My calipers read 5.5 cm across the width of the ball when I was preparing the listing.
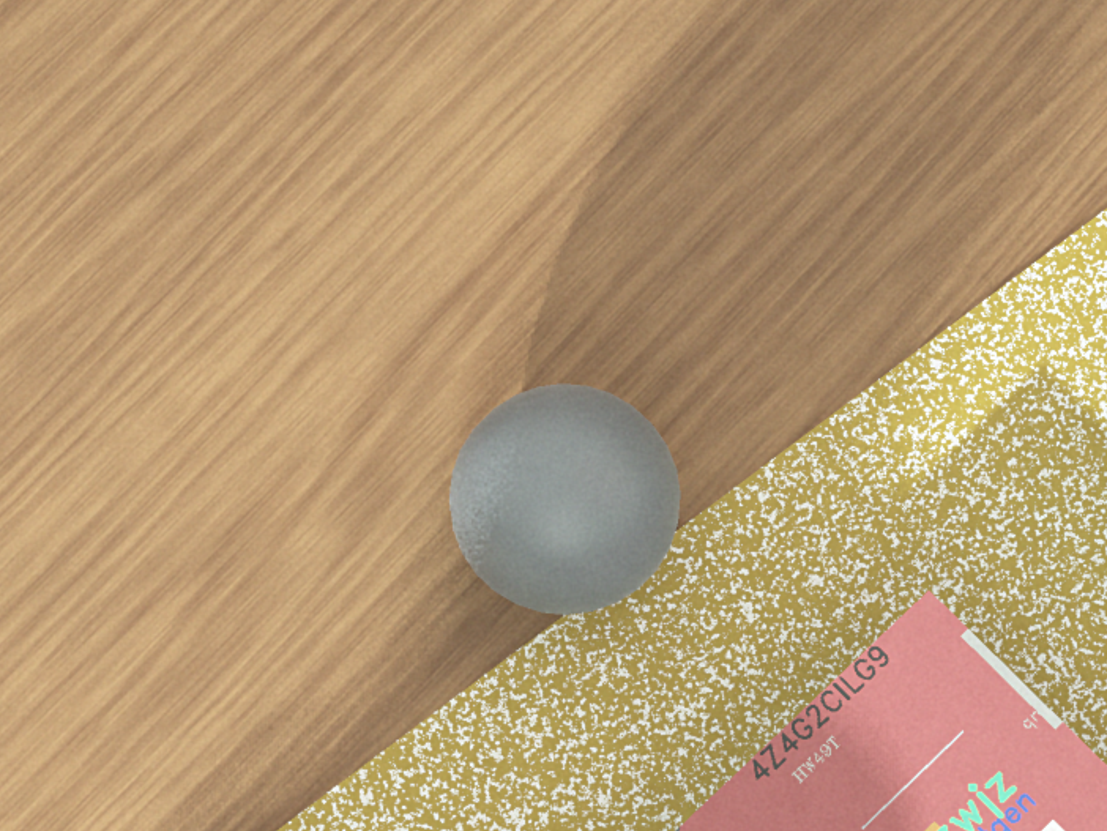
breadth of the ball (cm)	5.5
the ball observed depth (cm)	86.1
